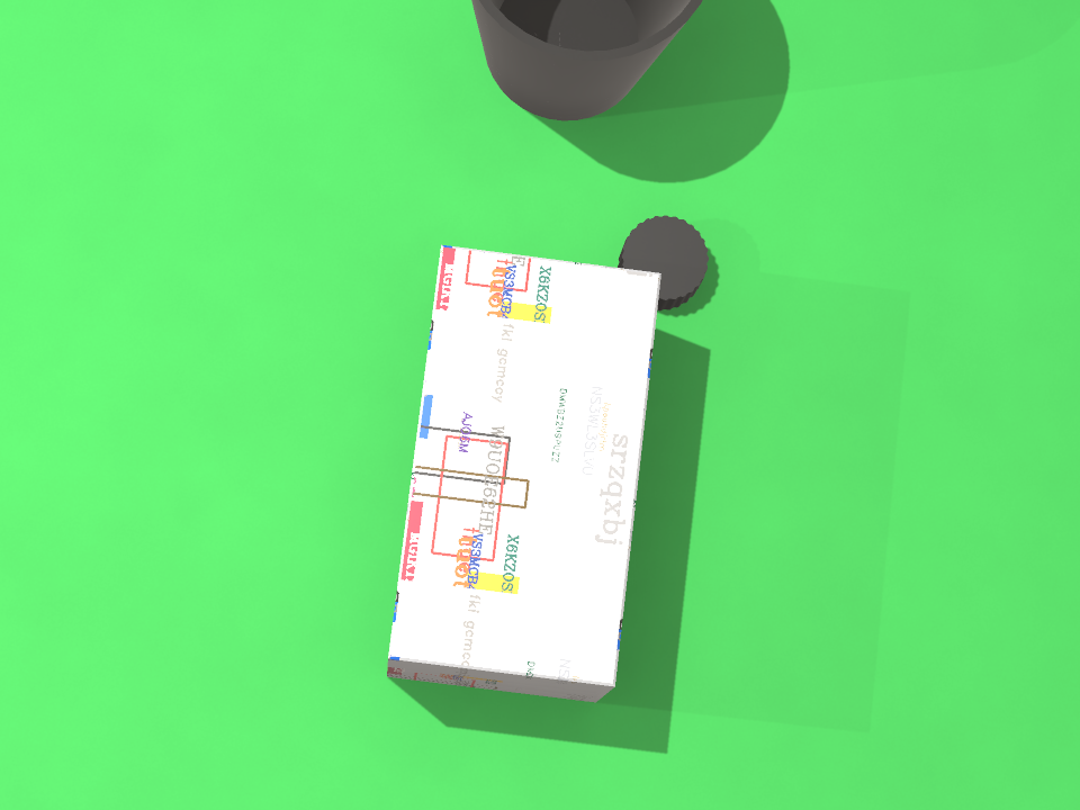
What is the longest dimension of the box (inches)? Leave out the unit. 5.2
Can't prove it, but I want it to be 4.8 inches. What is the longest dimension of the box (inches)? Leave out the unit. 5.2
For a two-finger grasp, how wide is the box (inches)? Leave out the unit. 2.6
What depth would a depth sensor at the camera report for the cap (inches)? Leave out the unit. 33.1
